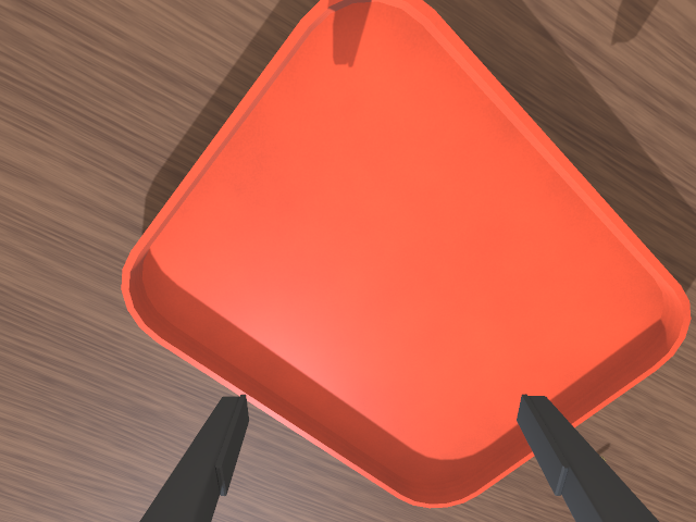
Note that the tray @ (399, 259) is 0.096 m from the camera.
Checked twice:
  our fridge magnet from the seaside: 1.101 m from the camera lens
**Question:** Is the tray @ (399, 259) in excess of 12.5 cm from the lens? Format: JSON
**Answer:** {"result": false}

